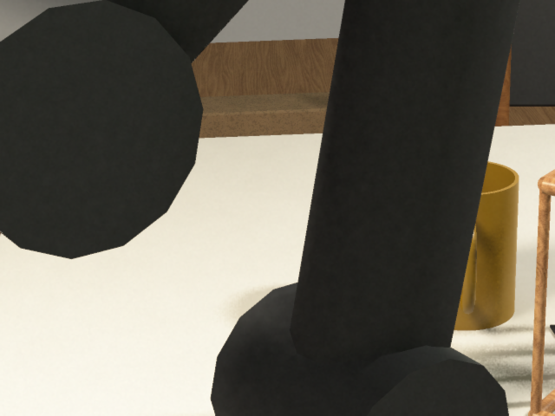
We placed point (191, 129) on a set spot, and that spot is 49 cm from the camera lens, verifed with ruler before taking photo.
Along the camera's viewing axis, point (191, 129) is 49 cm out.
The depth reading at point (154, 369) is 107 cm.
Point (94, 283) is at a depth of 124 cm.
